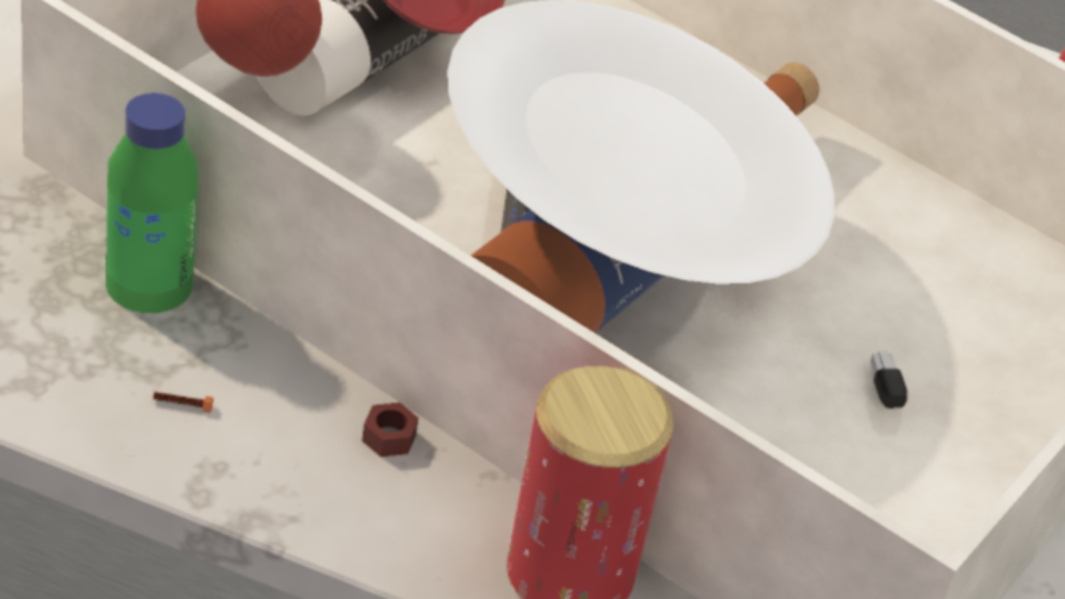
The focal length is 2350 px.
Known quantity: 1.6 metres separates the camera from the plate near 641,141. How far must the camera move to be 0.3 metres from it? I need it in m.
1.3 metres.
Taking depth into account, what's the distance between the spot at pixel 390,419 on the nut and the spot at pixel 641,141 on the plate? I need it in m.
0.26 metres.
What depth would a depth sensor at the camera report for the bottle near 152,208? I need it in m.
1.49 metres.
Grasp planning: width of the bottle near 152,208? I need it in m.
0.06 metres.
